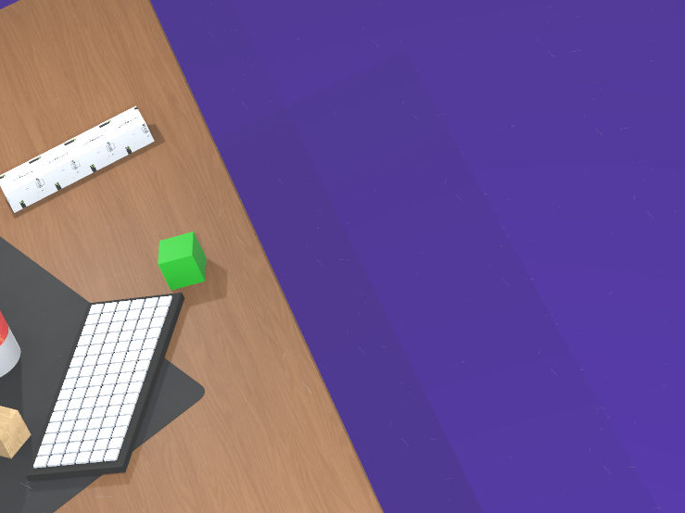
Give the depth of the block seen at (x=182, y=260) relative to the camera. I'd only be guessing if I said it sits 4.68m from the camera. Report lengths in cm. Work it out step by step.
Real size ≈ 5.8 cm
Endpoints: (159, 267), (204, 255)
Apparent size = √((204 − 159)² + (267 − 255)²) = 47 px
Focal length ≈ 3810 px
Depth = focal length × real size / apparent size = 3810 × 5.8 / 47 = 470.2 cm
